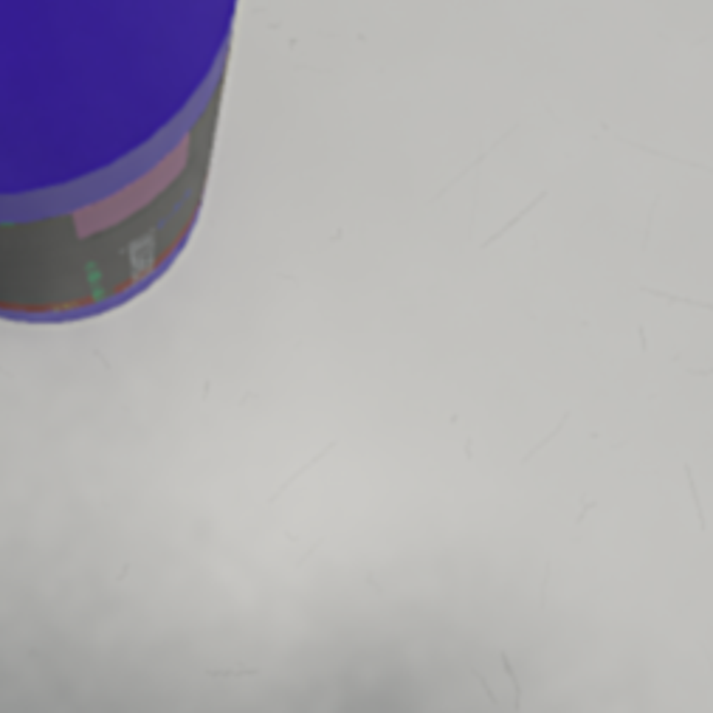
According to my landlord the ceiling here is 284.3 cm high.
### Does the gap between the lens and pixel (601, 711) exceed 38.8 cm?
No

